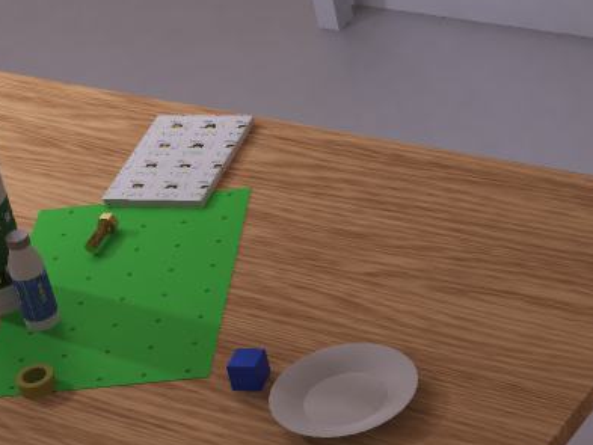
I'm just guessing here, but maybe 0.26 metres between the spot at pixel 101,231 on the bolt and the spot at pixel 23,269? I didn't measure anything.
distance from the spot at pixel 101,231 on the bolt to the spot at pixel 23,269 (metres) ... 0.22
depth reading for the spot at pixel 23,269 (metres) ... 2.97
